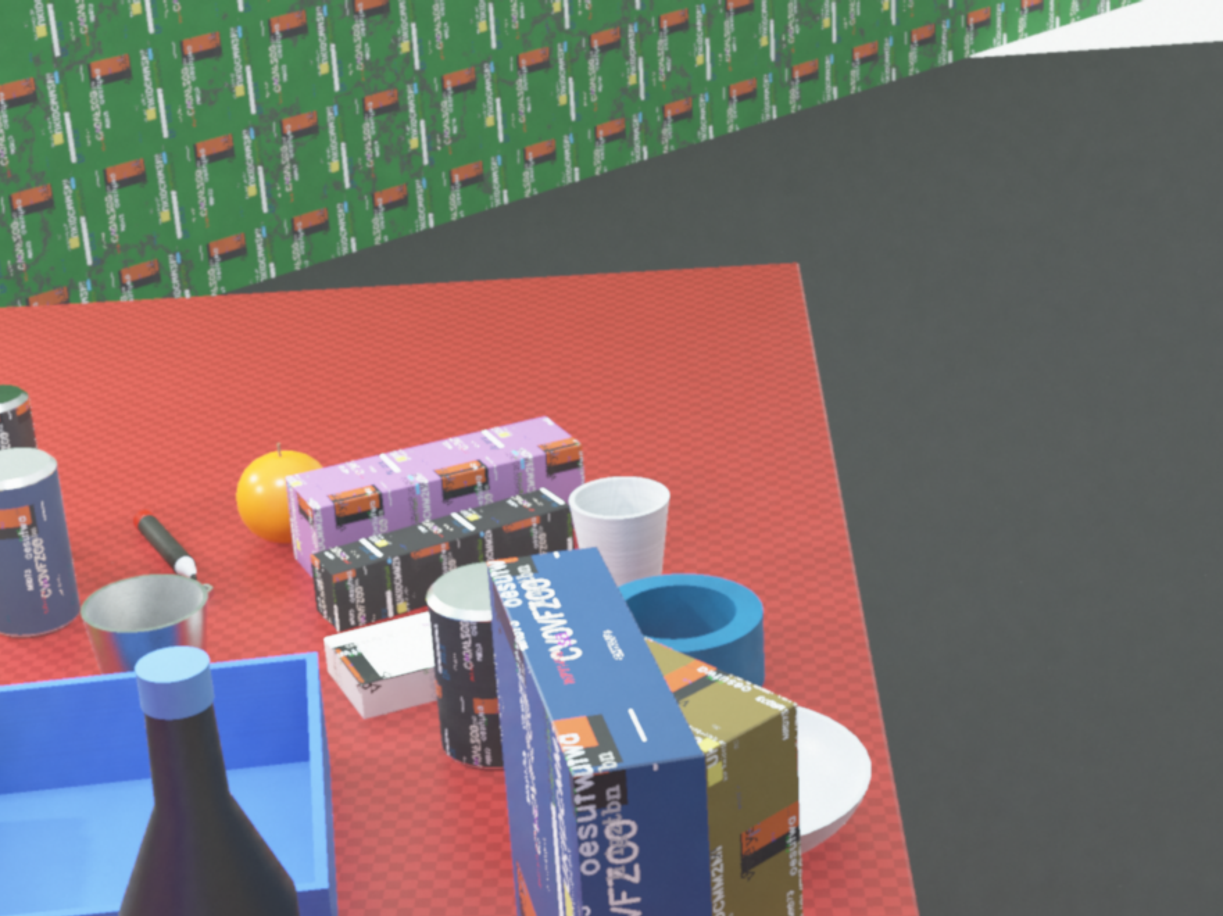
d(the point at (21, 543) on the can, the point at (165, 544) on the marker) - 15 cm
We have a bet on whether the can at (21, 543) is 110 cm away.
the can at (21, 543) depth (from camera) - 162 cm
